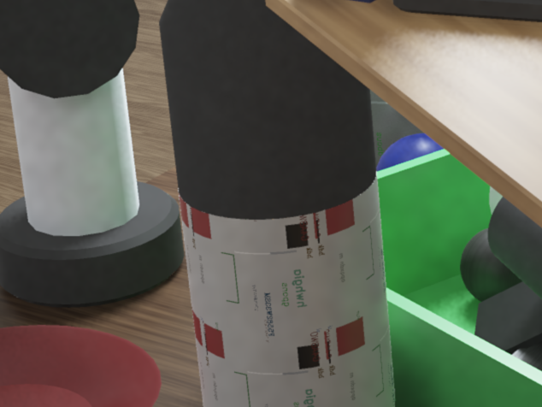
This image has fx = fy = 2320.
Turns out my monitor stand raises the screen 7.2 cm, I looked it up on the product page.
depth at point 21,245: 128.6 cm
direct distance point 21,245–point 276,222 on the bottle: 33.1 cm
